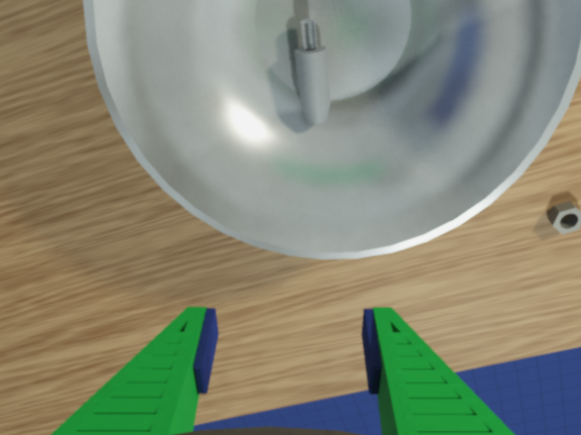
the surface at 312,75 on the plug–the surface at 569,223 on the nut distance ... 0.14 metres
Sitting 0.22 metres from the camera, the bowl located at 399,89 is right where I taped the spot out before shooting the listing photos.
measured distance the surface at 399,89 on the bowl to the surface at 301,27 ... 0.05 metres
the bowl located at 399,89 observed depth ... 0.22 metres
